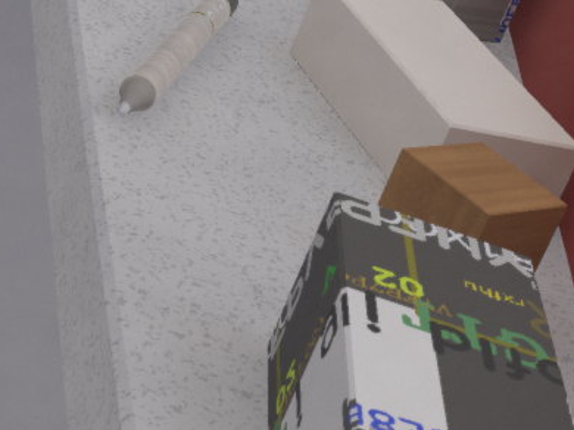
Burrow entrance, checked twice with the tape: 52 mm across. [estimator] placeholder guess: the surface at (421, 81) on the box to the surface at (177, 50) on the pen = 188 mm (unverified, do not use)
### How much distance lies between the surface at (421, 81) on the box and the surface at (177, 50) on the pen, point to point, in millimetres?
Approximately 64 mm

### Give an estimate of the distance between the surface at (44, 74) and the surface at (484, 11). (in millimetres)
Approximately 160 mm

